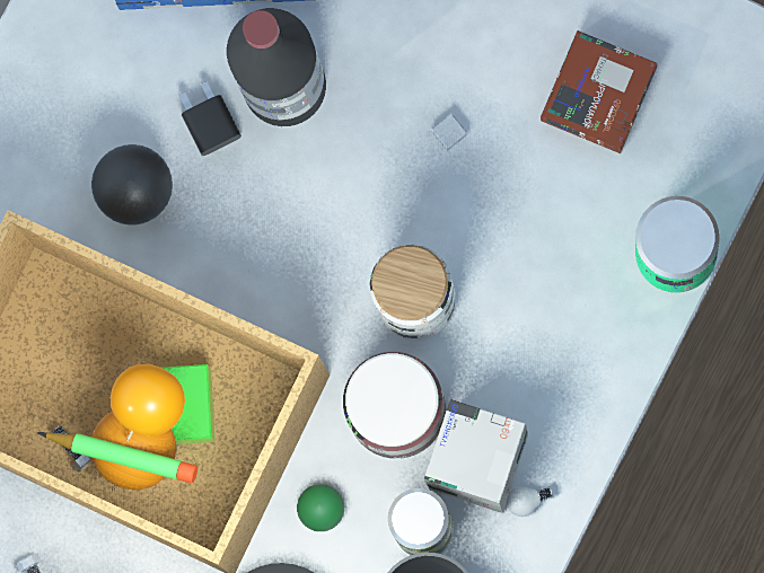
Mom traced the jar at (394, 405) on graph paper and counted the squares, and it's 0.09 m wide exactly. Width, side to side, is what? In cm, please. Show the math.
Real span = 9.0 cm (your figure)
There's nothing to calculate: the width is 9.0 cm.
